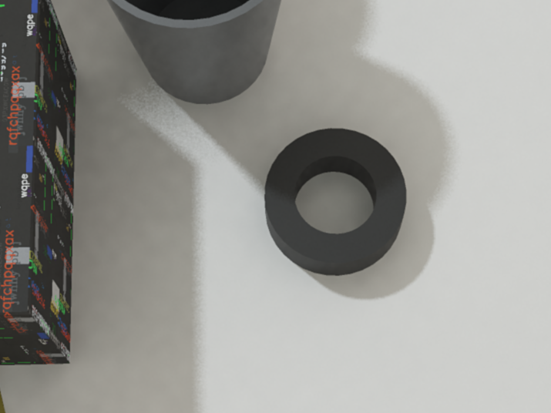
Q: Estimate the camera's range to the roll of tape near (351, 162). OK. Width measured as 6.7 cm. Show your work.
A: Real span = 6.7 cm (from the question)
Endpoints: (264, 201), (406, 201)
Apparent span = 406 - 264 = 142 px
Focal length ≈ 1350 px
Distance = focal length * real span / apparent span = 1350 * 6.7 / 142 = 63.7 cm
